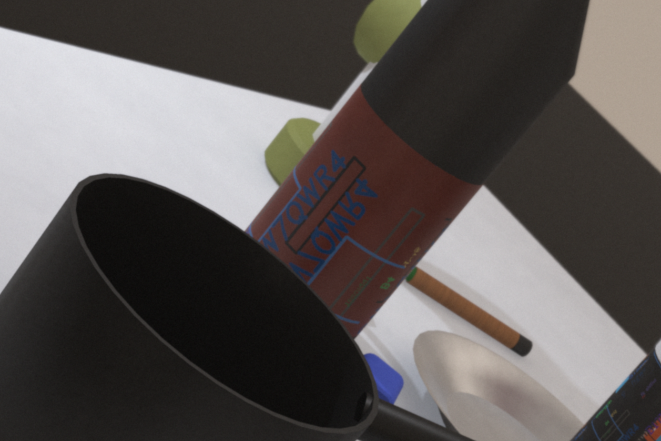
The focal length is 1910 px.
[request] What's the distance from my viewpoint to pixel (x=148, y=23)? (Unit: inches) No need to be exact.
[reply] ~145 inches
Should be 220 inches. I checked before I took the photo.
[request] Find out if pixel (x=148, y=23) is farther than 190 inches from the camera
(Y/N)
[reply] Y
